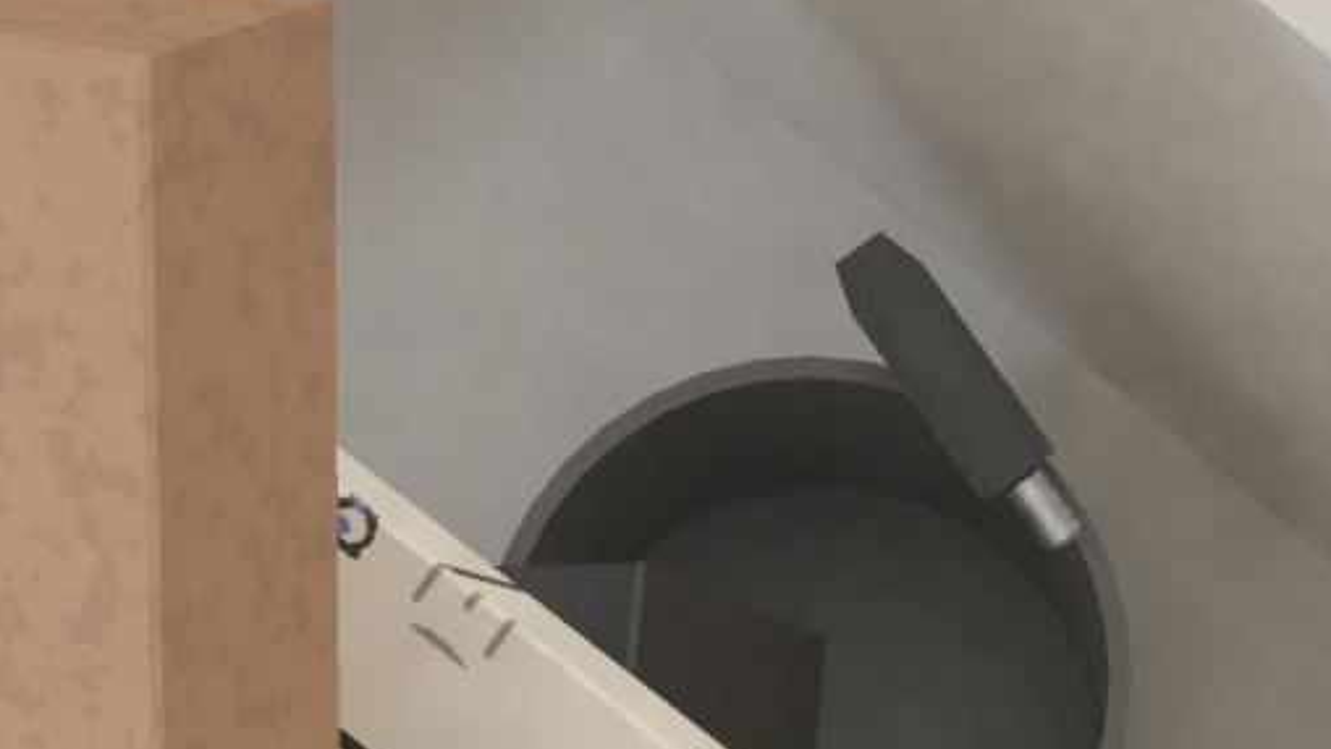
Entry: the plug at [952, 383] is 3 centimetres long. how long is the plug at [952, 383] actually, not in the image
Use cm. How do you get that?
Physical size = 3.0 cm, as given
No estimate is needed, so the answer is 3.0 cm.
